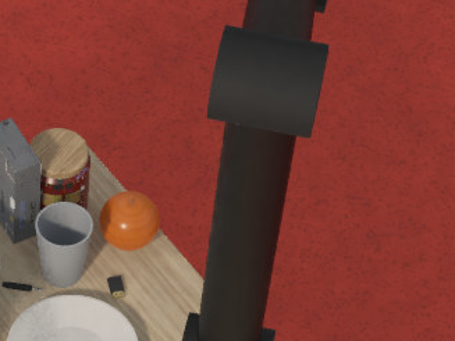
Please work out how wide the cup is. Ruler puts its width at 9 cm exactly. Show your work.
Physical span ≈ 9.0 cm (given)
No estimate is needed, so the answer is 9.0 cm.
